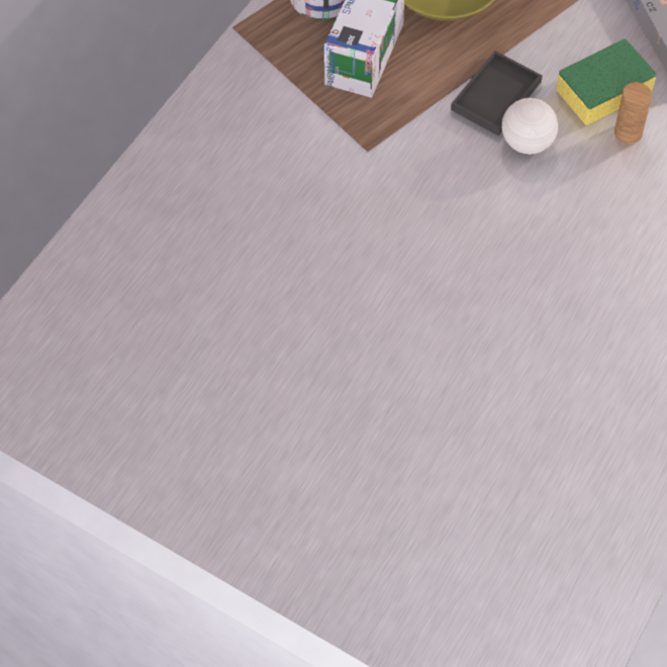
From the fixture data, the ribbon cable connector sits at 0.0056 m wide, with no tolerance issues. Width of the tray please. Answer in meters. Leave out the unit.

0.06

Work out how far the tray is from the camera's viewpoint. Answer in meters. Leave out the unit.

2.1

